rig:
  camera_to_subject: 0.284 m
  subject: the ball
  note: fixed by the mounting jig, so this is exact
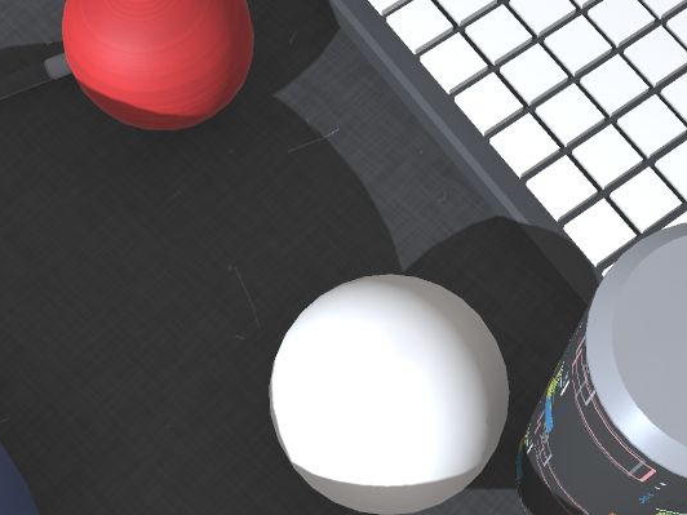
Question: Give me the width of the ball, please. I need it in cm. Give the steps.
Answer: Distance from the camera = 28.4 cm (given)
Endpoints: (304, 478), (473, 310)
Size in the image = sqrt((473 - 304)**2 + (478 - 310)**2) = 238 px
Focal length ~ 1060 px
Physical size = distance from the camera * size in the image / focal length = 28.4 * 238 / 1060 = 6.4 cm
